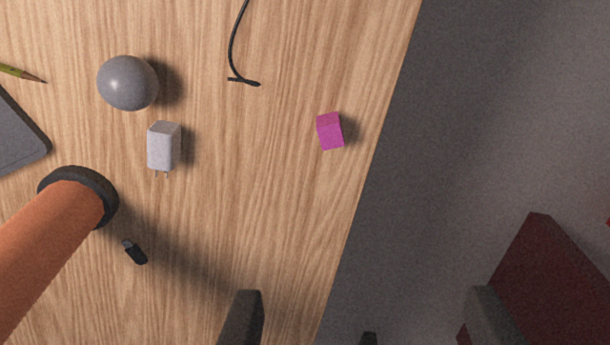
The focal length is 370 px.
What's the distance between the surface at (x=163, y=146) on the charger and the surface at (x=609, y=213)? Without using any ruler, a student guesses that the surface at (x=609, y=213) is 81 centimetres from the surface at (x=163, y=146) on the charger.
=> 170 centimetres
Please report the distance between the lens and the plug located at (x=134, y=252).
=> 53 centimetres
